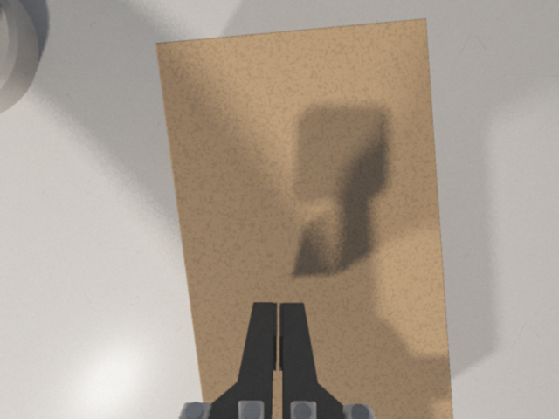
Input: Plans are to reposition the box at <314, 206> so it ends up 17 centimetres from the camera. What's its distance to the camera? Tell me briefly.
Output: Close to 15 centimetres.
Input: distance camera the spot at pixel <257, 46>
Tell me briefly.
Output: That's 14.4 centimetres.
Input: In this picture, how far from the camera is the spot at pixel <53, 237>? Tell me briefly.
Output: About 21.2 centimetres.
